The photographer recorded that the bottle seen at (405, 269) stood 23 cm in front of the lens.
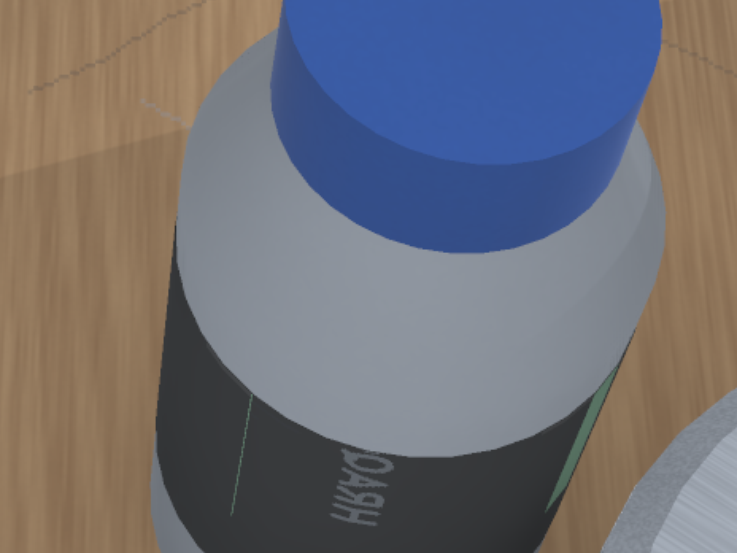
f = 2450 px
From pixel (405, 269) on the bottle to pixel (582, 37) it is 2.7 cm.
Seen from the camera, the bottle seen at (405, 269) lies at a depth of 23 cm.
